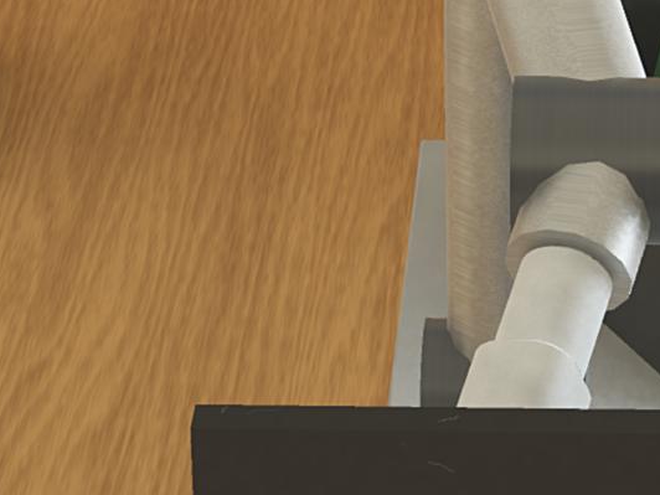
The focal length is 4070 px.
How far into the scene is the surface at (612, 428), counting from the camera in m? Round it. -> 1.5 m
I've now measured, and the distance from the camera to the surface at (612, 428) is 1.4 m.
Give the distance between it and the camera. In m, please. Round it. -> 1.4 m
